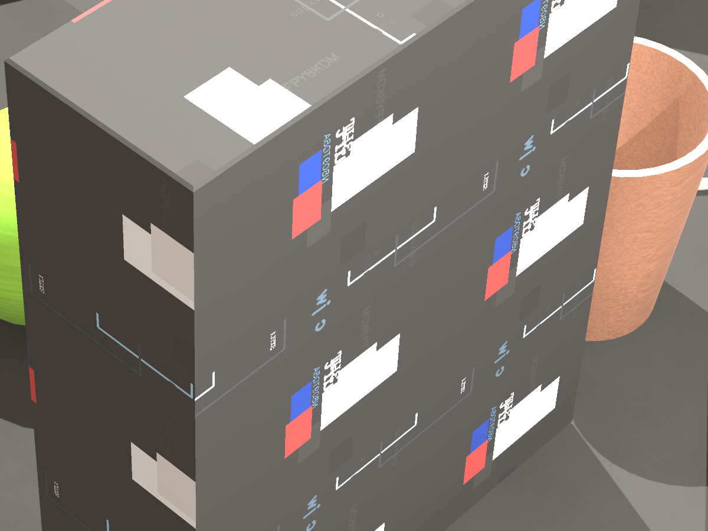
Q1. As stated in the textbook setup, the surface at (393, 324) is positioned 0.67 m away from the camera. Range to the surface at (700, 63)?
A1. 0.946 m

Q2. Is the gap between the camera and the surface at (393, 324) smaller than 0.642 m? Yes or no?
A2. no

